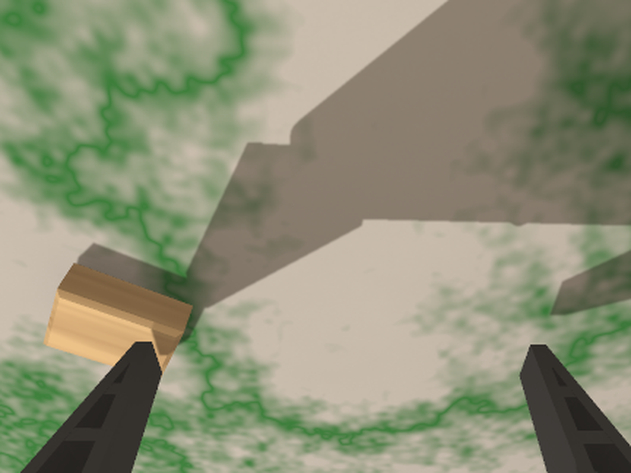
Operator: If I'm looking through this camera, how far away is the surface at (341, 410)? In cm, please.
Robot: About 19.1 cm.
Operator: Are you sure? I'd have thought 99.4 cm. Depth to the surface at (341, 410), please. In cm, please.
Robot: About 19.1 cm.
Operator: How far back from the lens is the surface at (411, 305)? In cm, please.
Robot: About 15.8 cm.
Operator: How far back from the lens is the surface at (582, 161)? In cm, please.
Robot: About 12.6 cm.
